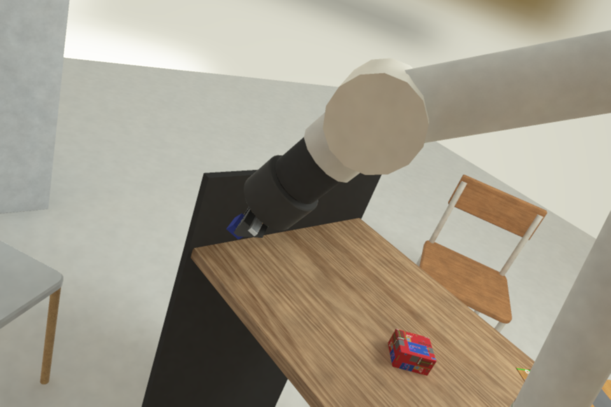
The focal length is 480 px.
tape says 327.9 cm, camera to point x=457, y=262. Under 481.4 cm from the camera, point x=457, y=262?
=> Yes
